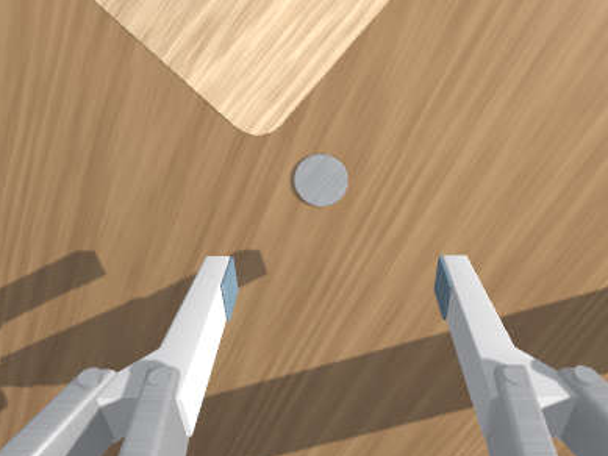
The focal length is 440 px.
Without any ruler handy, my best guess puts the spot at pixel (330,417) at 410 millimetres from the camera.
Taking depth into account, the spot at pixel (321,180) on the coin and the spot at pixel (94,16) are 113 millimetres apart.
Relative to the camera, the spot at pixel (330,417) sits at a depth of 245 millimetres.
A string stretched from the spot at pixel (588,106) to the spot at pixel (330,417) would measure 199 millimetres.
